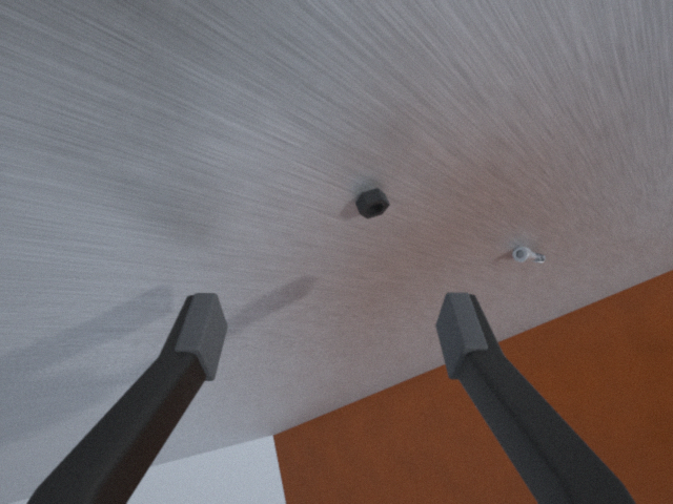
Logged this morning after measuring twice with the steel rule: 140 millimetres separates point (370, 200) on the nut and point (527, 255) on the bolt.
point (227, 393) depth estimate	345 millimetres.
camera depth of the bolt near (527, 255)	217 millimetres.
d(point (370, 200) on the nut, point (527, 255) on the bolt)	140 millimetres.
